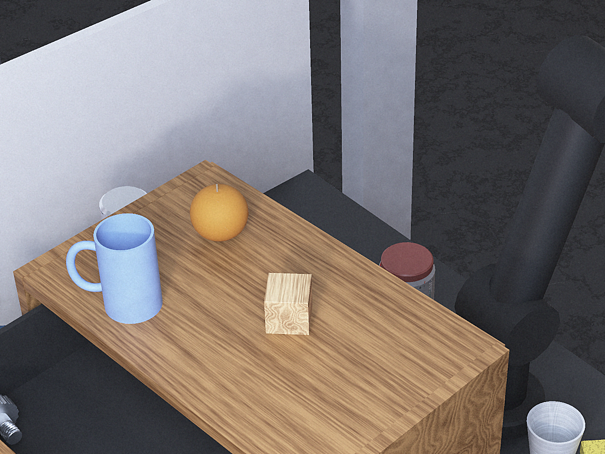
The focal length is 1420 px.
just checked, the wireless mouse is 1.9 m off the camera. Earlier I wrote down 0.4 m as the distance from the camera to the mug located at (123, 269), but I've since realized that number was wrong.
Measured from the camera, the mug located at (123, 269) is 1.5 m away.
